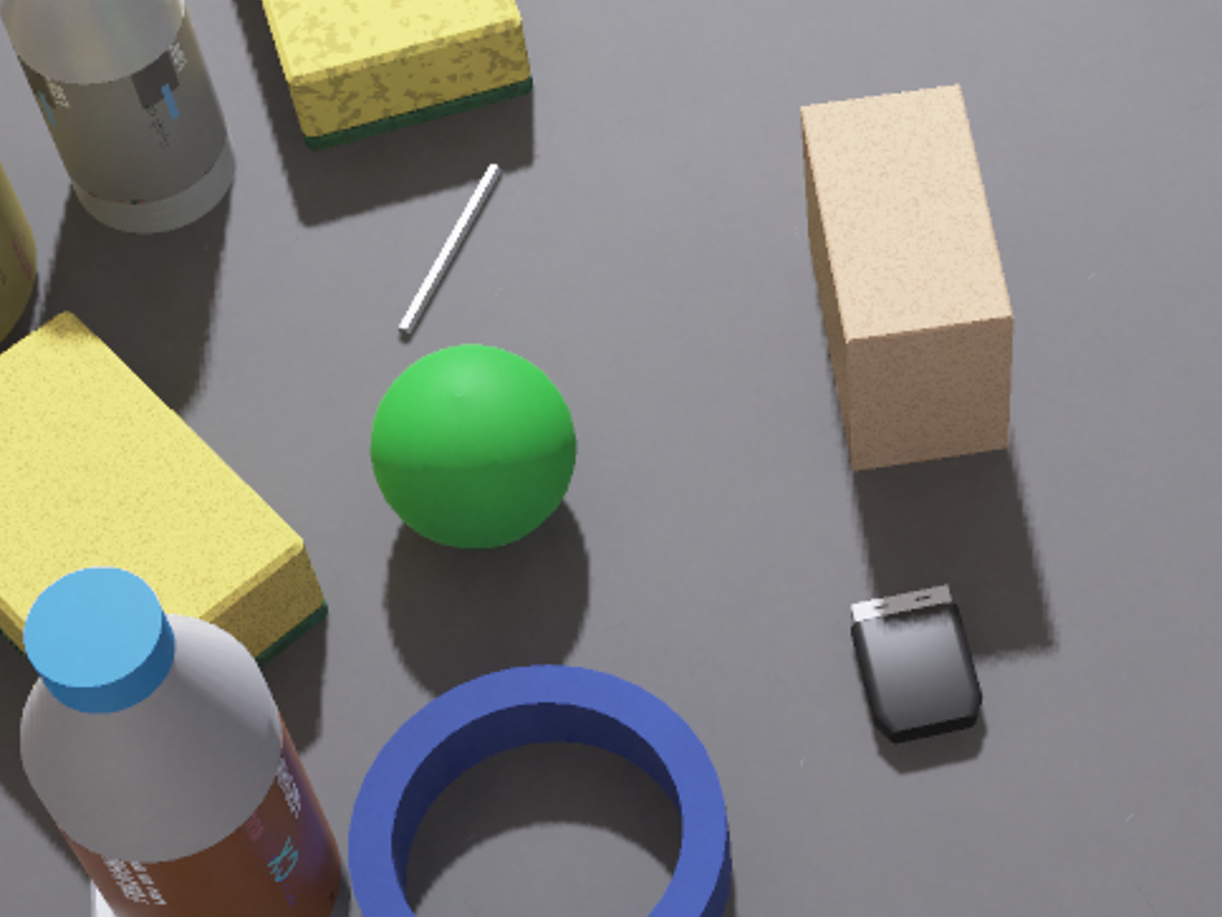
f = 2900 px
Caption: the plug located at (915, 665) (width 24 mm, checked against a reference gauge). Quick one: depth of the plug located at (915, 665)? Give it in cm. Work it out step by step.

True size = 2.4 cm, as given
Opposite edges: (862, 678), (967, 652)
Apparent size = √((967 - 862)² + (678 - 652)²) = 108 px
Depth = focal length × true size / apparent size = 2900 × 2.4 / 108 = 64.4 cm
